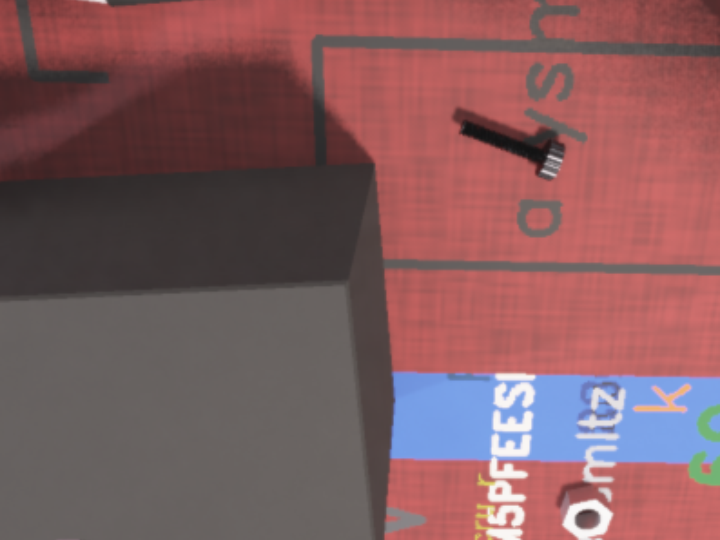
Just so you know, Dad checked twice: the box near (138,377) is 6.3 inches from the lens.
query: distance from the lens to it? 6.3 inches
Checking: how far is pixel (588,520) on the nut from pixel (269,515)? Approximately 5 inches
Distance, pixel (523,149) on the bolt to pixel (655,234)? Approximately 1.8 inches
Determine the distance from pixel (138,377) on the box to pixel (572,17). Approximately 5.1 inches
